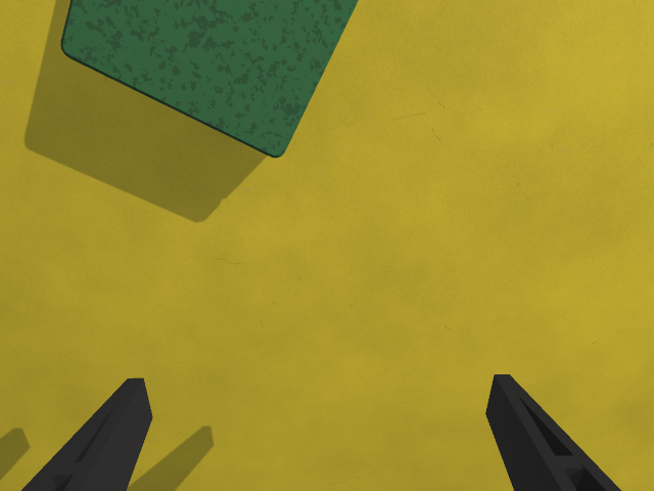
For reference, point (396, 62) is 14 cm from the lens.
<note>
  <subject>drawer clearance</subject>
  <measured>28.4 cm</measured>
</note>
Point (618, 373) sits 19.9 cm from the camera.
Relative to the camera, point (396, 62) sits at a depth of 14 cm.
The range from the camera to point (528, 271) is 17.5 cm.
